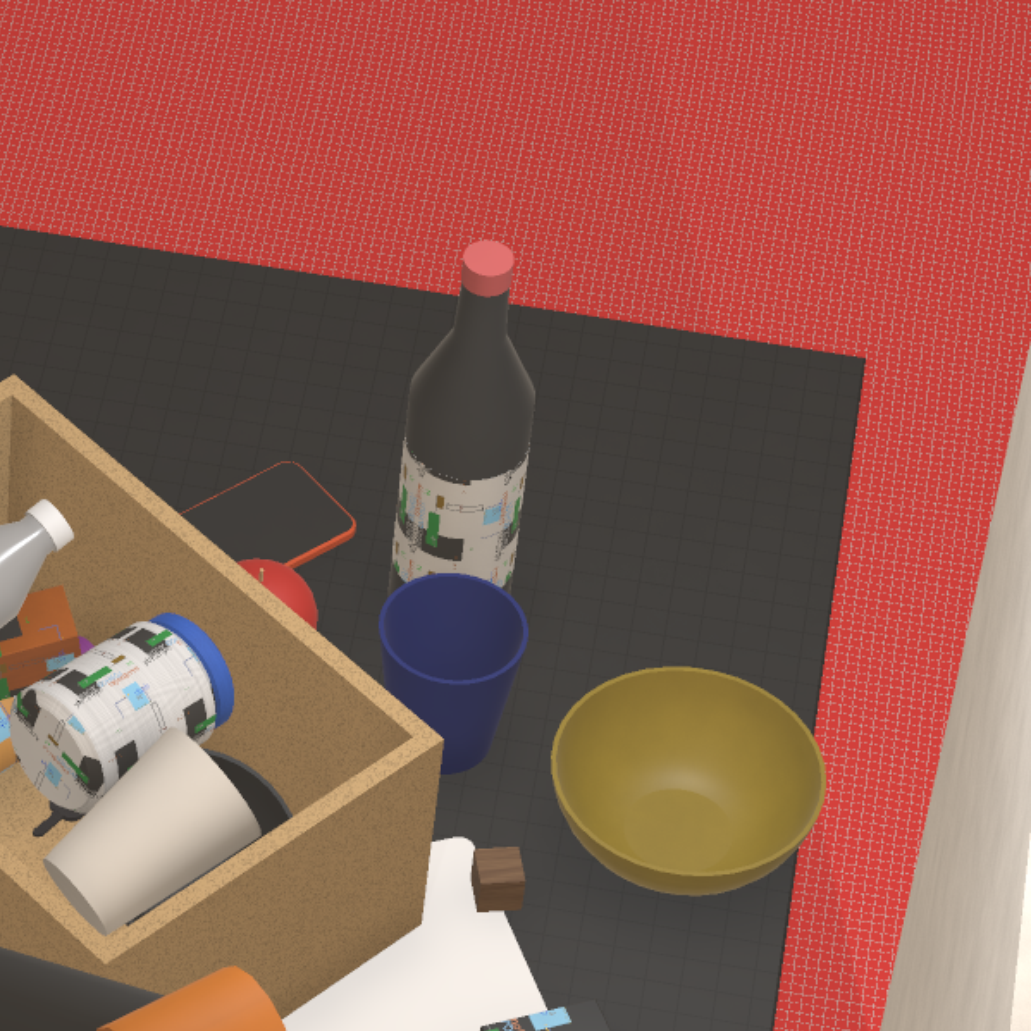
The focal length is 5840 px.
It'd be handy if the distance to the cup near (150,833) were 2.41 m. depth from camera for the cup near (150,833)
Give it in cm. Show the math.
Physical size ≈ 6.9 cm
Opposite edges: (105, 795), (190, 880)
Apparent size = √((190 − 105)² + (880 − 795)²) = 120 px
Distance from the camera = focal length × physical size ÷ apparent size = 5840 × 6.9 ÷ 120 = 335.8 cm
